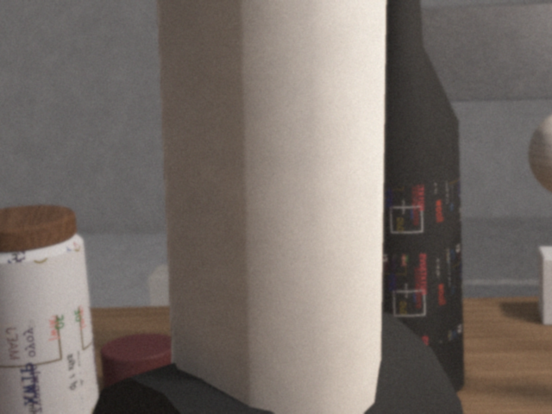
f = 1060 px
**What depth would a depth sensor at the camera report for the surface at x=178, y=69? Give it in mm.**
The depth is 350mm.

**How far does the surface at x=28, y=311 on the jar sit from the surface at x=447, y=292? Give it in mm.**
approx 273mm

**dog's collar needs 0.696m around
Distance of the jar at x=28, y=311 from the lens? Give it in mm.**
643mm.

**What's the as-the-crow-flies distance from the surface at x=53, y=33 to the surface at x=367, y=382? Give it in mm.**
3702mm or so.

